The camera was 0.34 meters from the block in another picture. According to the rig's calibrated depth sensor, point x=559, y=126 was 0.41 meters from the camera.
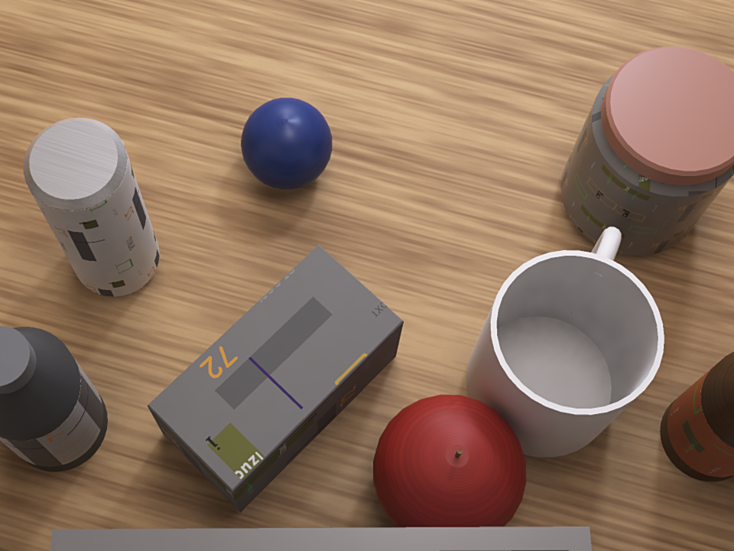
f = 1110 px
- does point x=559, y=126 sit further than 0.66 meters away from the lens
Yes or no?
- No
